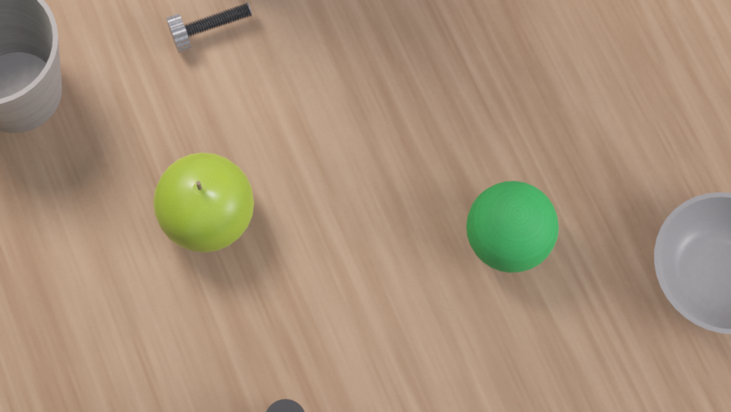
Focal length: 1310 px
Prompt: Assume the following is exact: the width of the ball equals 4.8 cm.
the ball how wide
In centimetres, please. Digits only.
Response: 4.8

